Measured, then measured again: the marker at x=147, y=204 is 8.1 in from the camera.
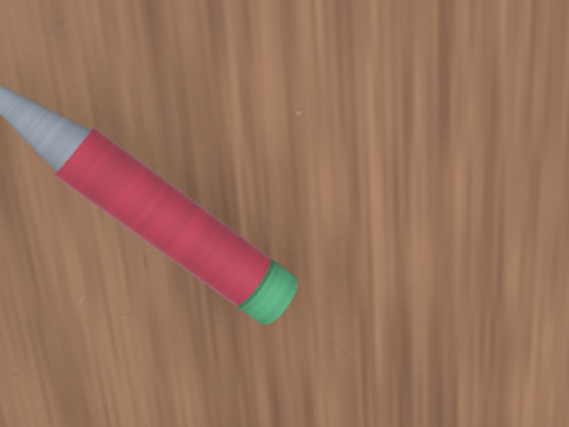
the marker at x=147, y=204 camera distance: 8.1 in.
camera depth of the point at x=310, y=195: 8.4 in.
